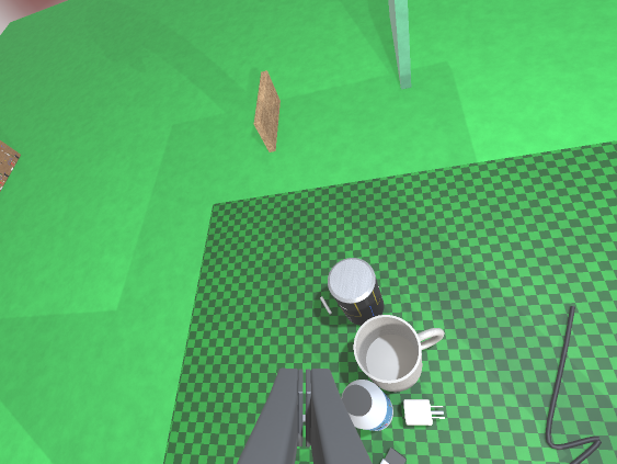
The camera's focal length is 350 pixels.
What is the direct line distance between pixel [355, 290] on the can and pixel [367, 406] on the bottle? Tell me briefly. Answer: 146 mm or so.
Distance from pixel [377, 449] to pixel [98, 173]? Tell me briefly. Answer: I get 2484 mm.
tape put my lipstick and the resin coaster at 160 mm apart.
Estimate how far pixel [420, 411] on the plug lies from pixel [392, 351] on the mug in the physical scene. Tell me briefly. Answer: 92 mm or so.
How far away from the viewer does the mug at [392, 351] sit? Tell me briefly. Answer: Roughly 529 mm from the viewpoint.
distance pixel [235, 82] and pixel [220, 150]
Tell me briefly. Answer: Somewhere around 614 mm.
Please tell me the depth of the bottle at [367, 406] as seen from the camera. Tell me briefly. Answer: Looks like 365 mm.
